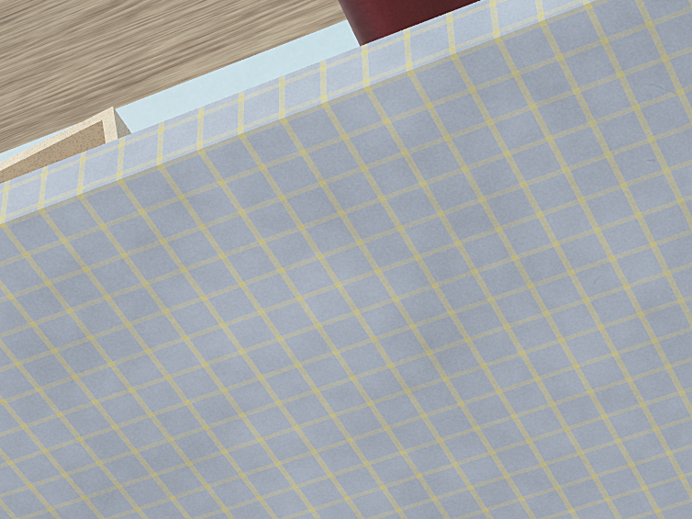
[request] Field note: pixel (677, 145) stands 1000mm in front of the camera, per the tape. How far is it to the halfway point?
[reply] 500mm
